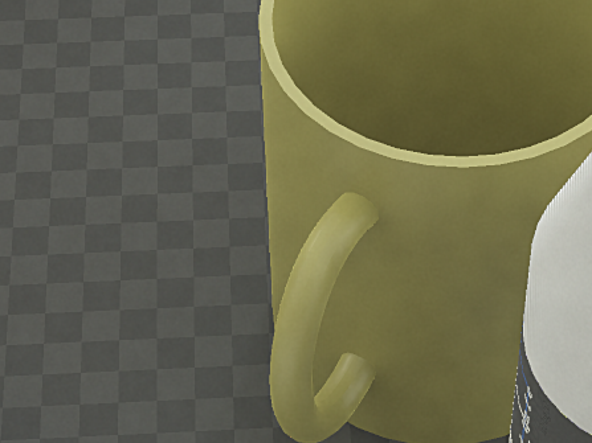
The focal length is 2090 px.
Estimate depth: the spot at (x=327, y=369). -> Roughly 53.6 centimeters
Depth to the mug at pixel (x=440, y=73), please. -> Roughly 56 centimeters
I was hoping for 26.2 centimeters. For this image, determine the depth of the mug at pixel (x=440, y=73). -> Roughly 56 centimeters
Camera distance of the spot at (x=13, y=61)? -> Roughly 63.1 centimeters
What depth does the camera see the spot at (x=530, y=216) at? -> Roughly 47.2 centimeters
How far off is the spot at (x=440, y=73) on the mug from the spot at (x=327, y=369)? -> Roughly 8.7 centimeters
